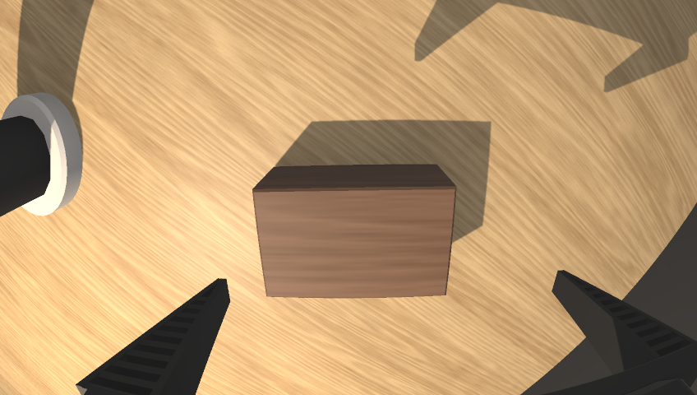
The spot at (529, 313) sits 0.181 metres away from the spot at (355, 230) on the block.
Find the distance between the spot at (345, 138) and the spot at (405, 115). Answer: about 0.039 metres
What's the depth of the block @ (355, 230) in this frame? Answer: about 0.179 metres
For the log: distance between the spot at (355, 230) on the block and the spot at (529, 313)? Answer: 0.181 metres
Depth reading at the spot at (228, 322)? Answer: about 0.264 metres
